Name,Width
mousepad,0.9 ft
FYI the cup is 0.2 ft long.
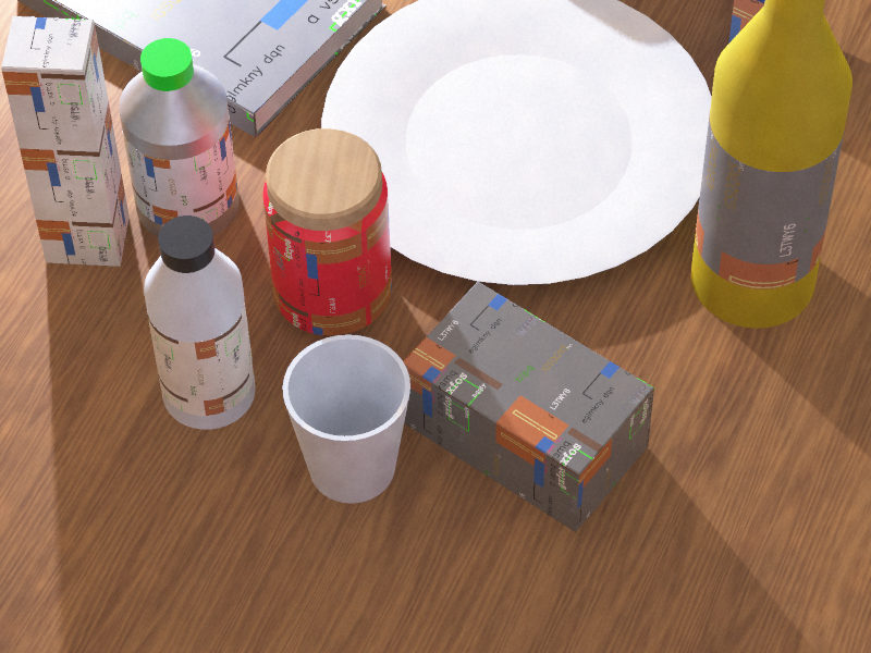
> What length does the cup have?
0.2 ft
